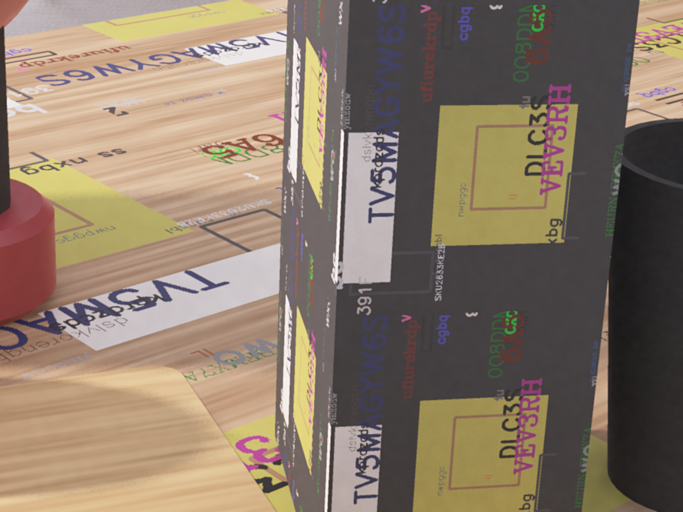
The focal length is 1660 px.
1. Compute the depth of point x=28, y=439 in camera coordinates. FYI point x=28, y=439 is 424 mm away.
That's given as 424 mm.
